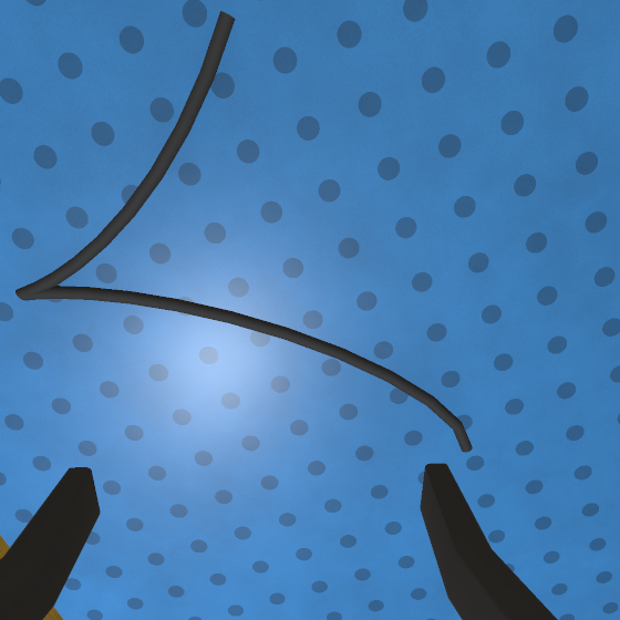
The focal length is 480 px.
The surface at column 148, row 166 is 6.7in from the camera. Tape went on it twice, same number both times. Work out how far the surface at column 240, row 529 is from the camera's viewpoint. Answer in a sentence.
Along the camera's viewing axis, the surface at column 240, row 529 is 8.9in out.
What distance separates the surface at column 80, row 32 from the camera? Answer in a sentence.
The range from the camera to the surface at column 80, row 32 is 6.1in.
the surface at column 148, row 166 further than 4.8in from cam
yes
